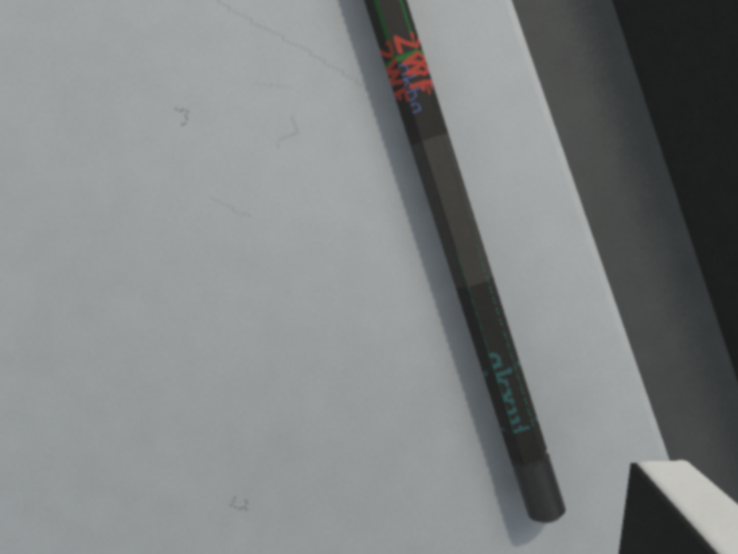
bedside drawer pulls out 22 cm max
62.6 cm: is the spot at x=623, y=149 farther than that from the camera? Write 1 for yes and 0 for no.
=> 1
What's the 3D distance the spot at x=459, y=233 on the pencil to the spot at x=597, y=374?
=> The direct distance between the spot at x=459, y=233 on the pencil and the spot at x=597, y=374 works out to 4.5 cm.
